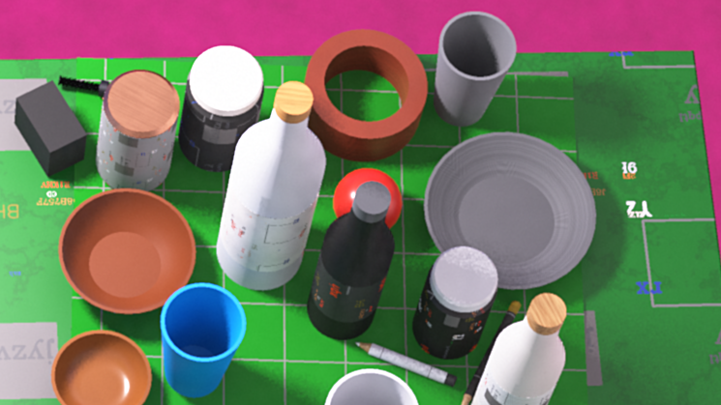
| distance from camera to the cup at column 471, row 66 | 326 centimetres. |
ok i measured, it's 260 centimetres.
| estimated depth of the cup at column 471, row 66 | 260 centimetres. |
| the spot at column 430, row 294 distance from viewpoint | 246 centimetres. |
